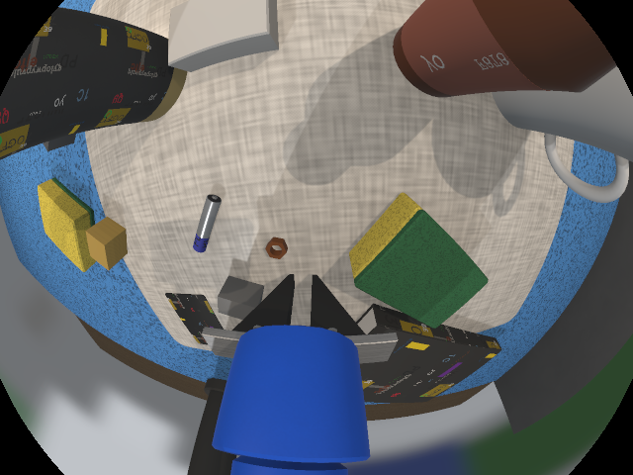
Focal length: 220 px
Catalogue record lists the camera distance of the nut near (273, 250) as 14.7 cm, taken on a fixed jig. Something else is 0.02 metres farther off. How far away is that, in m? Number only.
0.167

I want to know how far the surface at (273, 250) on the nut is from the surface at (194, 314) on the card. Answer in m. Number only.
0.127

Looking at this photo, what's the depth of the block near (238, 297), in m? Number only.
0.147

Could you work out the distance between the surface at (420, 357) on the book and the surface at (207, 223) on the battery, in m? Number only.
0.231

